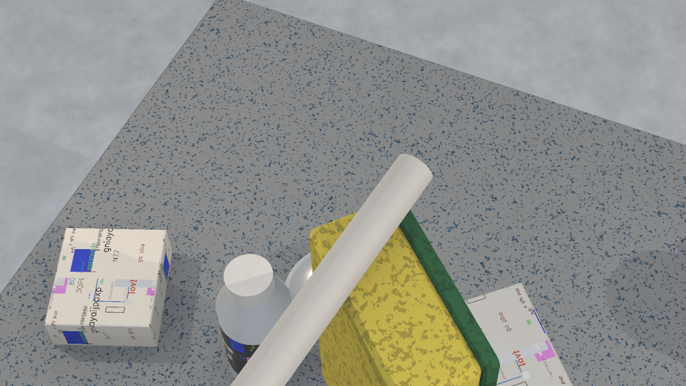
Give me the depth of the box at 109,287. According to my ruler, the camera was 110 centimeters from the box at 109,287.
The camera is 110 centimeters from the box at 109,287.

